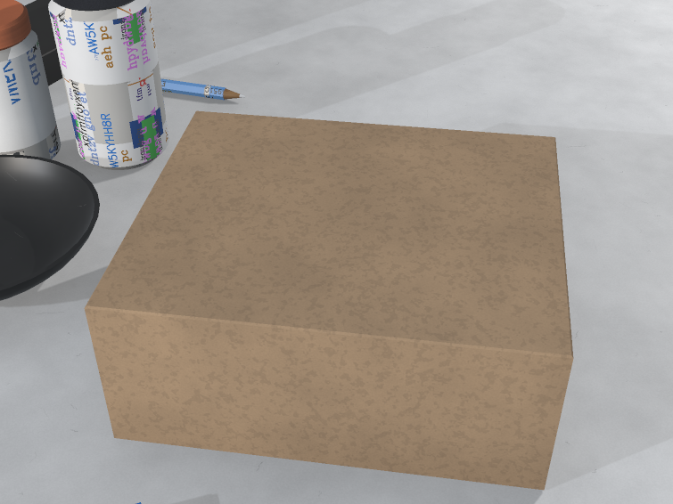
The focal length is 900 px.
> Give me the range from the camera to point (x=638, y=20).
0.801 m
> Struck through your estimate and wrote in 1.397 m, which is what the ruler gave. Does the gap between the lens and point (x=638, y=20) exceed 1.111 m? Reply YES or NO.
YES
